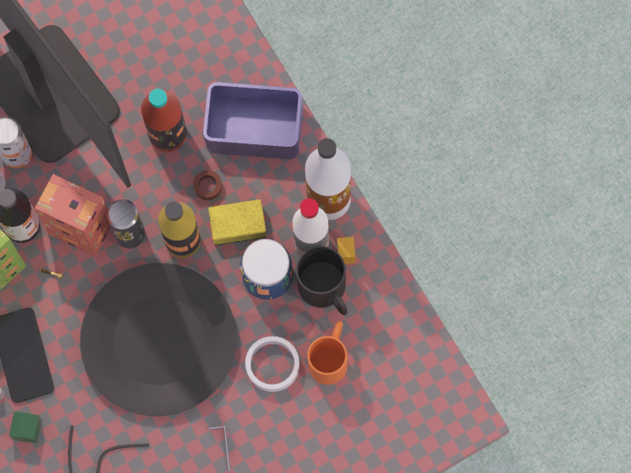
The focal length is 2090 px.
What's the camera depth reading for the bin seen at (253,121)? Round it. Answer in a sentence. Seen from the camera, the bin seen at (253,121) lies at a depth of 3.7 m.
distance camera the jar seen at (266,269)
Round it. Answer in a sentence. The camera is separated from the jar seen at (266,269) by 3.5 m.
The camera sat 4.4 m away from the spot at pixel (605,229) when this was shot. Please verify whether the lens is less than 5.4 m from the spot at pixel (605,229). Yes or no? Yes.
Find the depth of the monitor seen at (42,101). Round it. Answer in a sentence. In camera coordinates, the monitor seen at (42,101) has a depth of 3.7 m.
